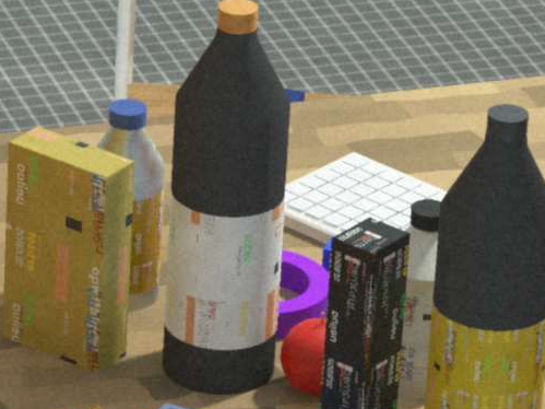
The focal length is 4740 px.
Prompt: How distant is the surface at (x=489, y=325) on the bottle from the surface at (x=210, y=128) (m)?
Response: 0.27 metres

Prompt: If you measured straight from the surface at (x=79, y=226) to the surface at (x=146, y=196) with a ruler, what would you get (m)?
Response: 0.11 metres

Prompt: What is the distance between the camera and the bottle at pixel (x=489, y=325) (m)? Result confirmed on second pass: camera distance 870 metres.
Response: 870 metres can't be right. It looks like about 3.46 metres.

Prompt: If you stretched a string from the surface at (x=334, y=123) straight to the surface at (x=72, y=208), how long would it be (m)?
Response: 0.51 metres

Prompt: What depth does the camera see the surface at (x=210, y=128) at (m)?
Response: 3.57 metres

